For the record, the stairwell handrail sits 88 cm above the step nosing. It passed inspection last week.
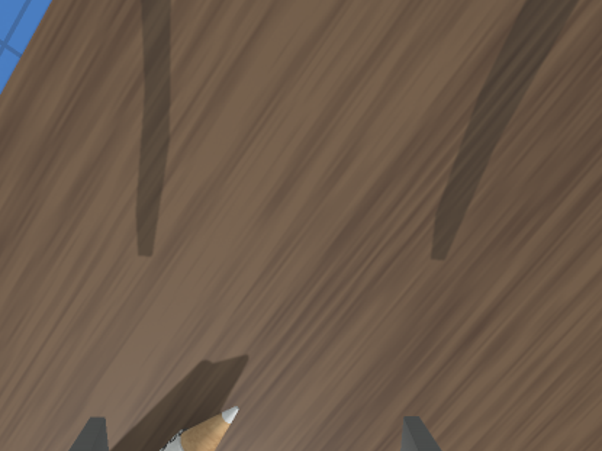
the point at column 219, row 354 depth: 16.9 cm
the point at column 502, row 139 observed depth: 16.1 cm
